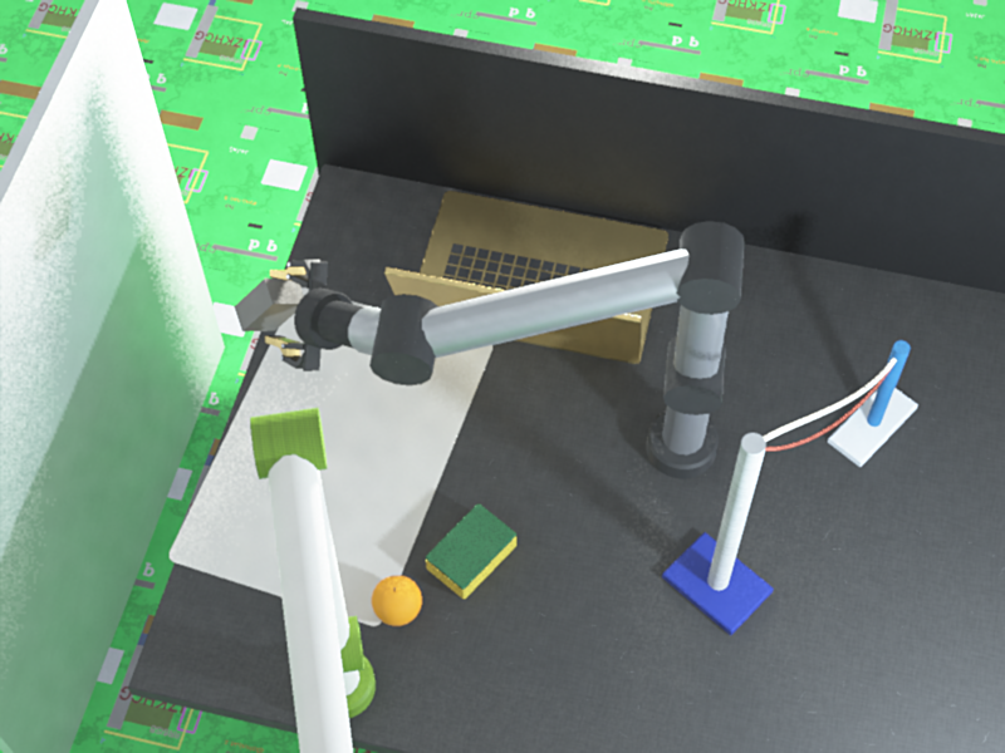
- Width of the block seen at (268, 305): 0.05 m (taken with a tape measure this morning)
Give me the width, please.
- 0.05 m
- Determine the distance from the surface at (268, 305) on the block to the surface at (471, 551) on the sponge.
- 0.35 m
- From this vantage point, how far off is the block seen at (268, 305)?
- 1.75 m
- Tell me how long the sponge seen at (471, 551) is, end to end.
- 0.09 m
